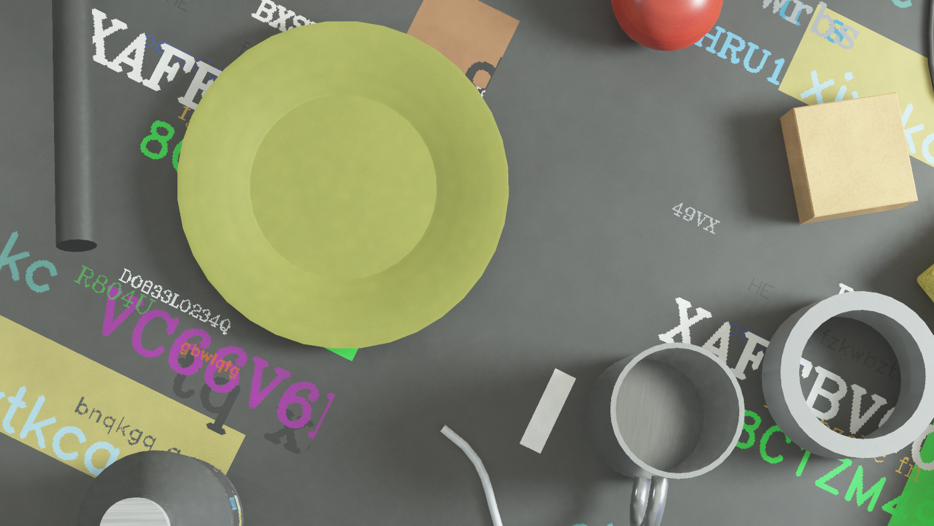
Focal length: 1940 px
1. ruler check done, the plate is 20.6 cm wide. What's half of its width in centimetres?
10.3 cm
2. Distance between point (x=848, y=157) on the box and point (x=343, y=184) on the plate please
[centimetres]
31.9 cm
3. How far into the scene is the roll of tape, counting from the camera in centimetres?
122.2 cm
